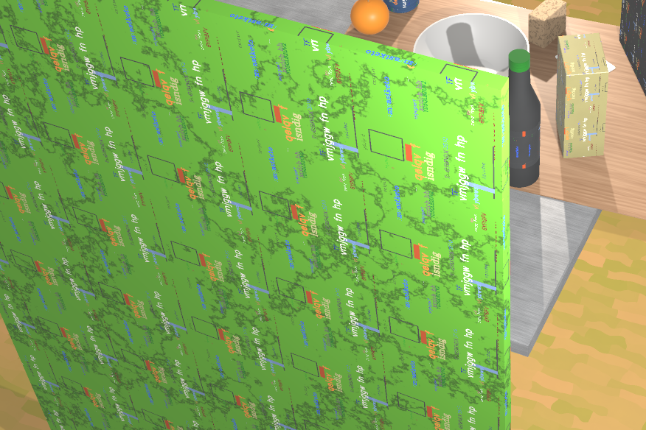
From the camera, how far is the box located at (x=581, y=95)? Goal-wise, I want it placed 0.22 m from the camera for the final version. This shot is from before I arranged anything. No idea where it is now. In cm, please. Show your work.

True span ~ 18.6 cm
Edges: (582, 34), (582, 156)
Span in the image = 156 - 34 = 122 px
Focal length ~ 1360 px
Depth = focal length * true span / span in the image = 1360 * 18.6 / 122 = 207.3 cm
